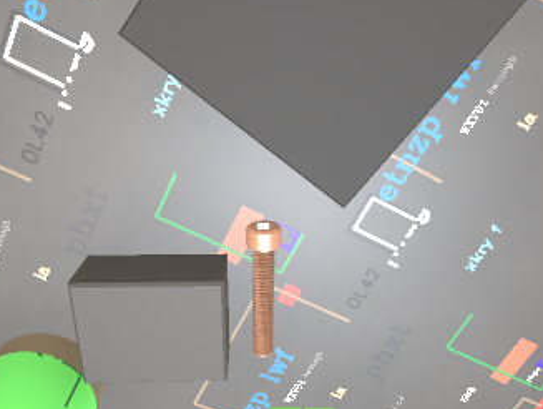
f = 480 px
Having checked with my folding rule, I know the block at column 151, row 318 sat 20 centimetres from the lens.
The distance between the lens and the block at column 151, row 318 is 20 centimetres.
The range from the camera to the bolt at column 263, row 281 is 21.7 centimetres.
